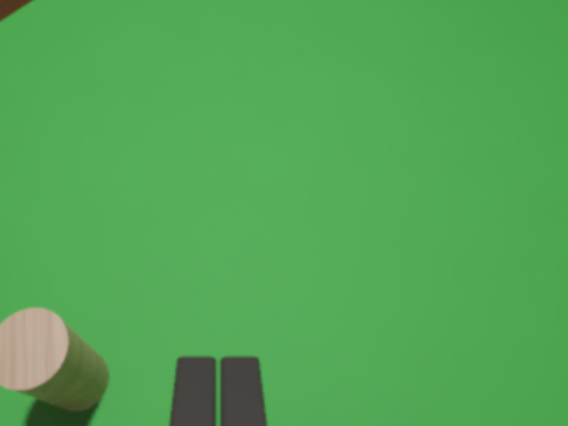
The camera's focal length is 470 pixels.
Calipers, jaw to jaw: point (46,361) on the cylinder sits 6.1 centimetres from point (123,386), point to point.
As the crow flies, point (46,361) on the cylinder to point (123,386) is 6.1 centimetres.
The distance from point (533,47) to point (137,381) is 29.1 centimetres.
